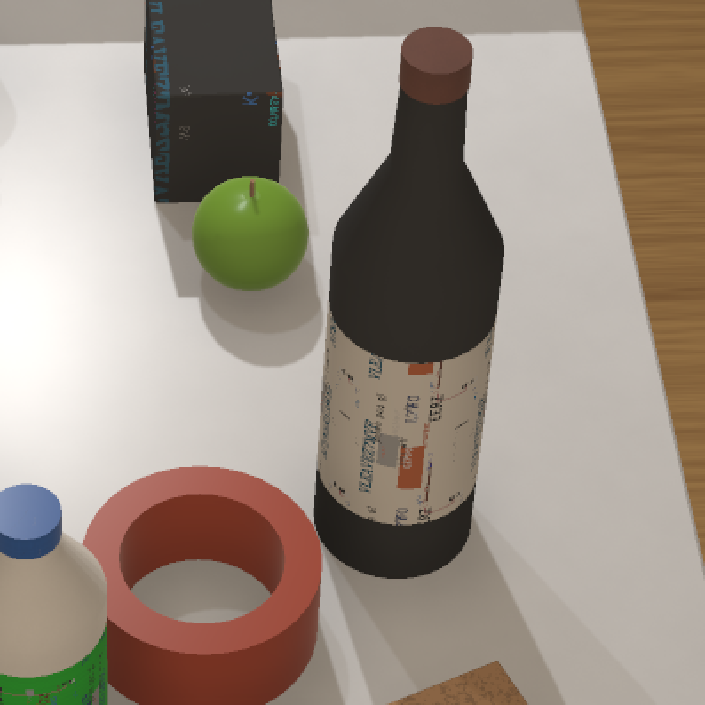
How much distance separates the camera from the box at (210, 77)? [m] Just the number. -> 1.62
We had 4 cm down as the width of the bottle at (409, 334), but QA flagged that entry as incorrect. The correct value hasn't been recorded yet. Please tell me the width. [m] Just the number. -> 0.07
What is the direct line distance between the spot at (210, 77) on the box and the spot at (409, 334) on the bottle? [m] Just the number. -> 0.29
